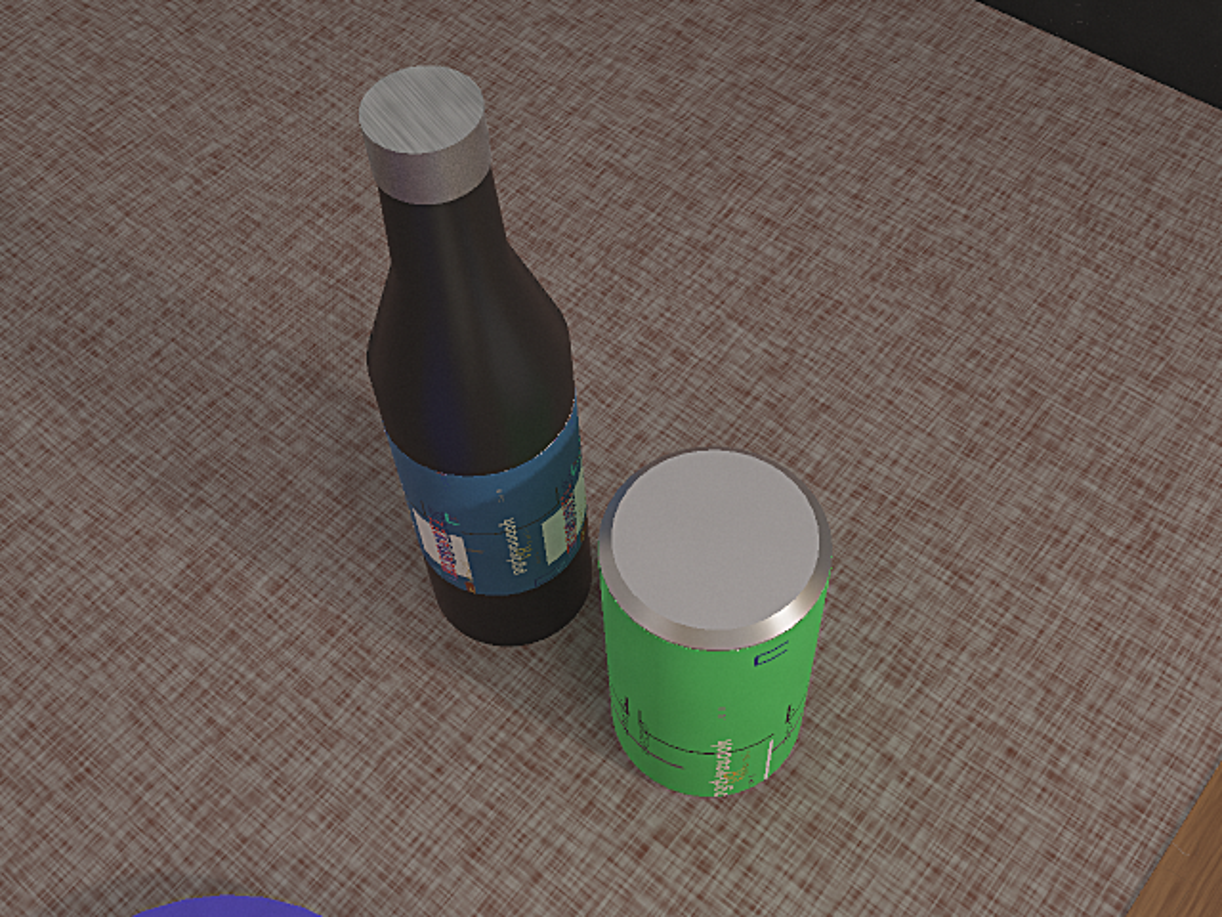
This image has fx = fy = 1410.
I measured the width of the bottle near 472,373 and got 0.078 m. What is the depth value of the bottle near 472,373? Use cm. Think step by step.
Real size = 7.8 cm (from the question)
Opposite edges: (373, 383), (565, 327)
Apparent size = √((565 − 373)² + (383 − 327)²) = 200 px
Distance = focal length × real size ÷ apparent size = 1410 × 7.8 ÷ 200 = 55.0 cm
